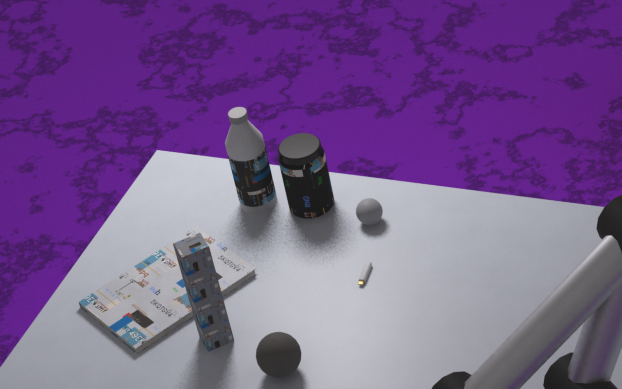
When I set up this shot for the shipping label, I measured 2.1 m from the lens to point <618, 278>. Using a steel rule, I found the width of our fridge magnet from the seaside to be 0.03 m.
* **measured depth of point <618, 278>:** 2.1 m
